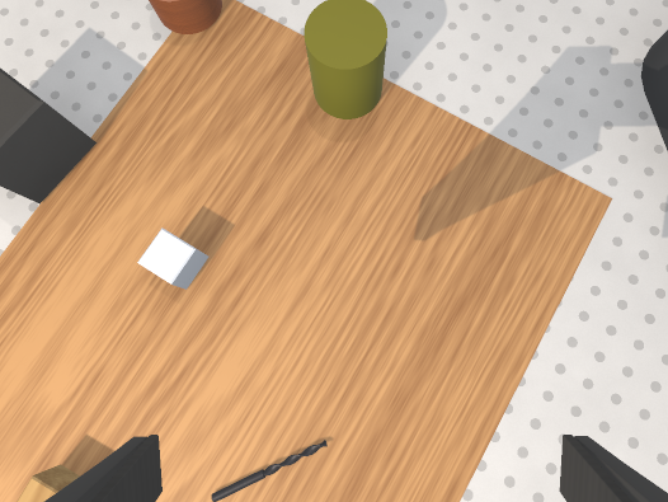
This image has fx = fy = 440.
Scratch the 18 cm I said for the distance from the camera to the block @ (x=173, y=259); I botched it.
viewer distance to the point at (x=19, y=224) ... 25.1 cm
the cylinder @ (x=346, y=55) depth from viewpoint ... 21 cm
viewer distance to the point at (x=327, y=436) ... 21.8 cm
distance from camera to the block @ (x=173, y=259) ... 22 cm
